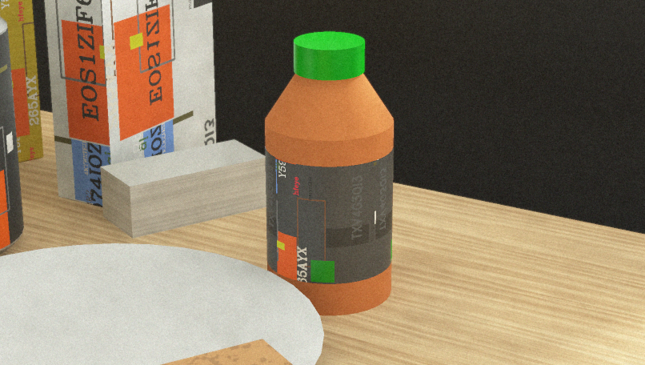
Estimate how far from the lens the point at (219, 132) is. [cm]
109.9
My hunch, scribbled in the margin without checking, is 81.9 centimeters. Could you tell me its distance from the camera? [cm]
109.9
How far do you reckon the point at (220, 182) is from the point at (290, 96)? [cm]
12.6
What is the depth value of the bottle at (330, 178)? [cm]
60.1
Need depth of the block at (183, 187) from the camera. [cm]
71.2
